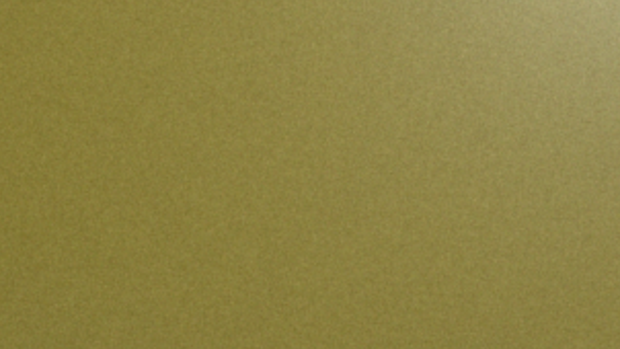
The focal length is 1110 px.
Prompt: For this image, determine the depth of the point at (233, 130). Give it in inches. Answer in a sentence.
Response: The depth is 8 in.

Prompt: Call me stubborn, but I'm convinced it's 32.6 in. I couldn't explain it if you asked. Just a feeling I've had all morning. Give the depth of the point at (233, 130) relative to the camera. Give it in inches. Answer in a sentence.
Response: I'd estimate 8 in.

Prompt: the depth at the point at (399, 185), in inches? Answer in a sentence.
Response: The point at (399, 185) sits about 7.7 in away.

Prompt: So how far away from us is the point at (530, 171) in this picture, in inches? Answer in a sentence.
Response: I'd estimate 7.6 in.

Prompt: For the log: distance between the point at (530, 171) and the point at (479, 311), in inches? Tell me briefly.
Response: approx 1 in

